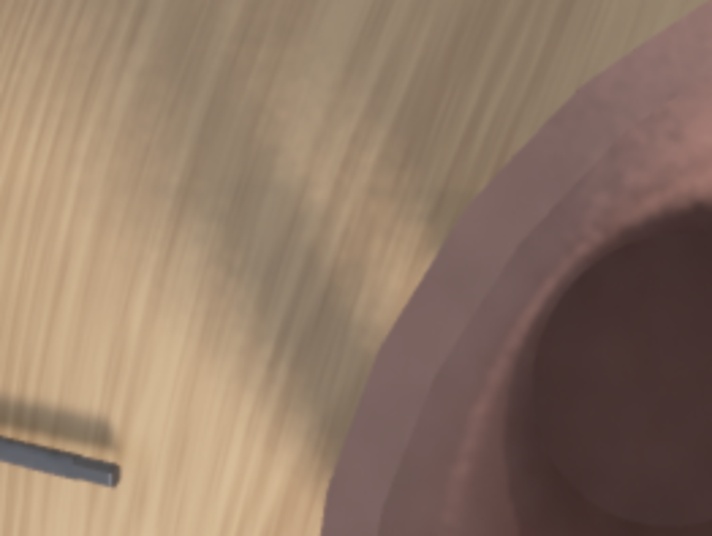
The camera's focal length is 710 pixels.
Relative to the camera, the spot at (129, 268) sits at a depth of 0.15 metres.
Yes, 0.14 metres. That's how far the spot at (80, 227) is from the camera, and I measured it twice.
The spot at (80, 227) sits 0.14 metres from the camera.
